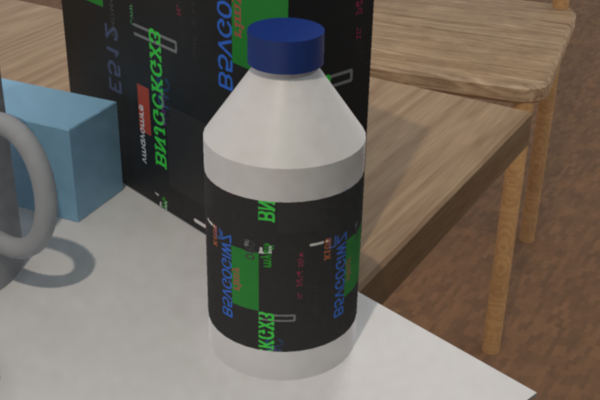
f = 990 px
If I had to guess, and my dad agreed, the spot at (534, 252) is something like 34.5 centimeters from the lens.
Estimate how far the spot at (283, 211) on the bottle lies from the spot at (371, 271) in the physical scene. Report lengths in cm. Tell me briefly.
Looks like 13.2 centimeters.
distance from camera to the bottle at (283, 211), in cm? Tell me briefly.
Close to 38.3 centimeters.
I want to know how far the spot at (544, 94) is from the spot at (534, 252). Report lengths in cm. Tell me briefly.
roughly 55.1 centimeters
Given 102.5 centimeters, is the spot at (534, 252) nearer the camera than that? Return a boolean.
False
